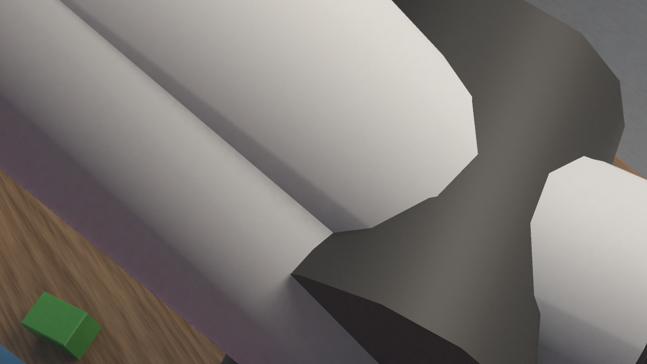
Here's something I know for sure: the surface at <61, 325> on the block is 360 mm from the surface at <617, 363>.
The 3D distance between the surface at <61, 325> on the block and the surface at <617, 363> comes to 360 mm.
